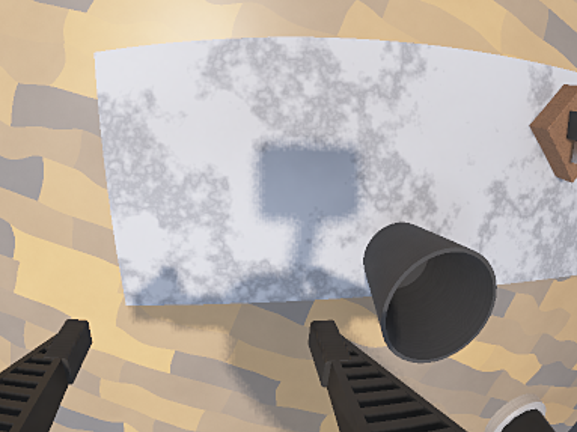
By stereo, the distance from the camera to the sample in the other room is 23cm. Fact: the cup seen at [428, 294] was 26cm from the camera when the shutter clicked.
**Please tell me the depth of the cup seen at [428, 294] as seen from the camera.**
26cm

